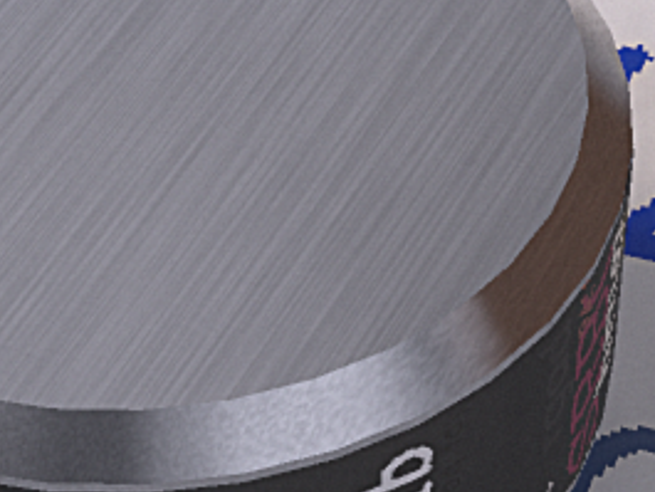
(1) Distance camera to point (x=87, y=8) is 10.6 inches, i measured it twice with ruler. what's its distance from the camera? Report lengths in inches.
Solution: That's given as 10.6 inches.
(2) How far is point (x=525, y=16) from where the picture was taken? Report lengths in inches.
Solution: It's 10.6 inches away.
